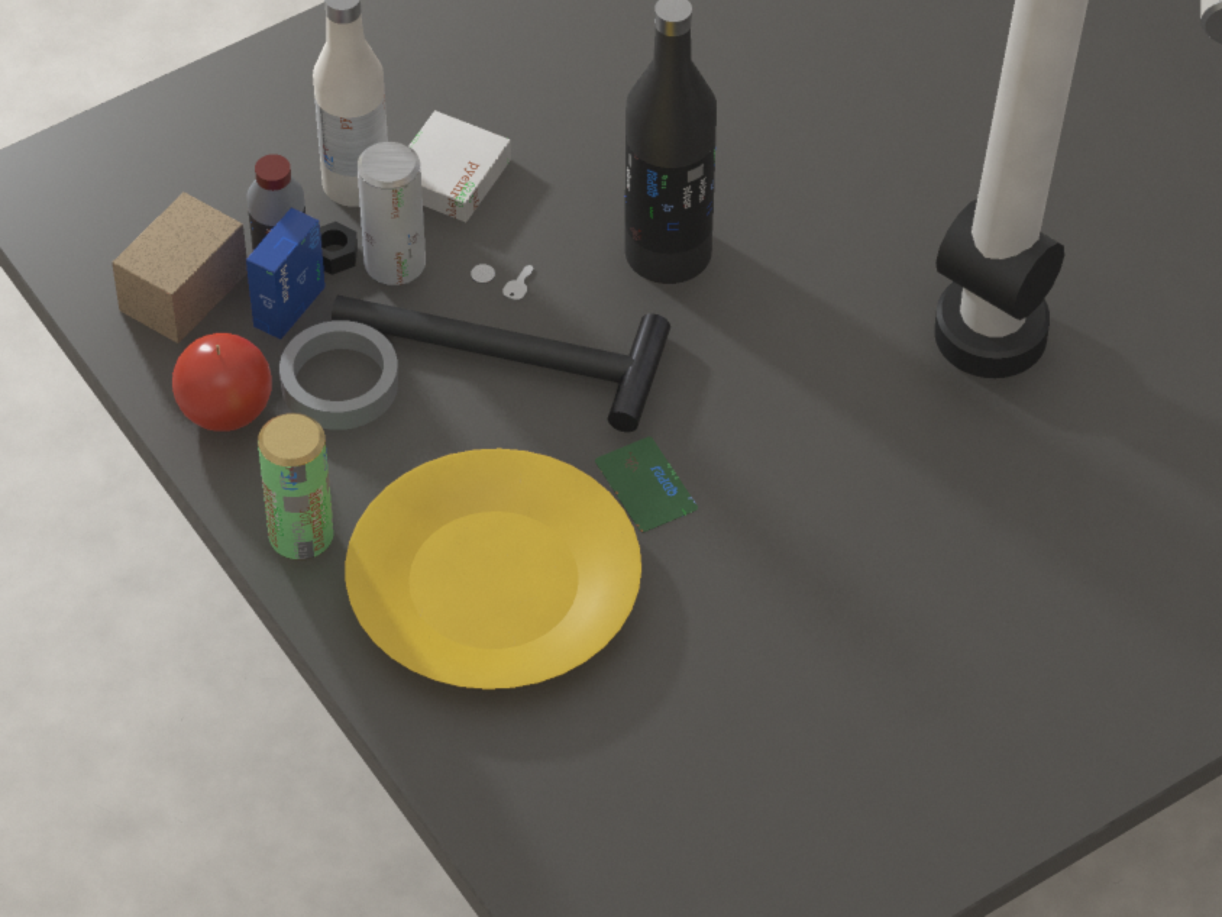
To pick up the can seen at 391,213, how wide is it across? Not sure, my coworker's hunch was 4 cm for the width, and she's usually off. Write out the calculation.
Depth ~ 324.7 cm
Edge pixels: (361, 215), (422, 211)
Span in pixels = sqrt((422 - 361)**2 + (215 - 211)**2) = 61 px
Focal length ~ 3840 px
Actual span = depth * span in pixels / focal length = 324.7 * 61 / 3840 = 5.2 cm
